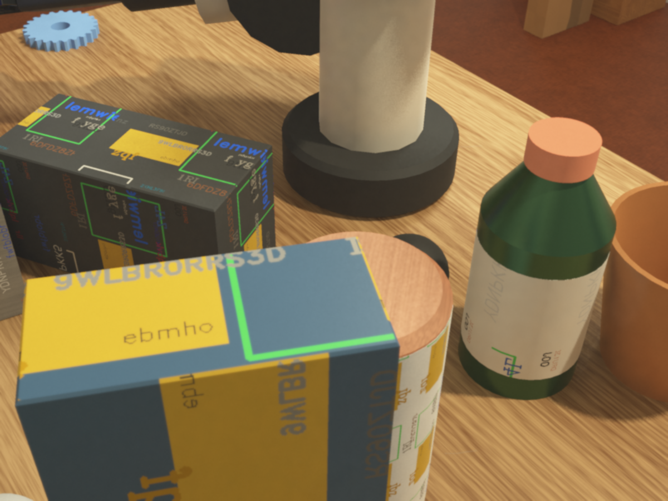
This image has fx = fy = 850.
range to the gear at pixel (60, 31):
27 inches
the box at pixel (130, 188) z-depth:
16 inches
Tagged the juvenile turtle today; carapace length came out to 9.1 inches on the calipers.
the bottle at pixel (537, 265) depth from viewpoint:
14 inches
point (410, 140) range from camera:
21 inches
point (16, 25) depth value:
101 inches
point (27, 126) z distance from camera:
18 inches
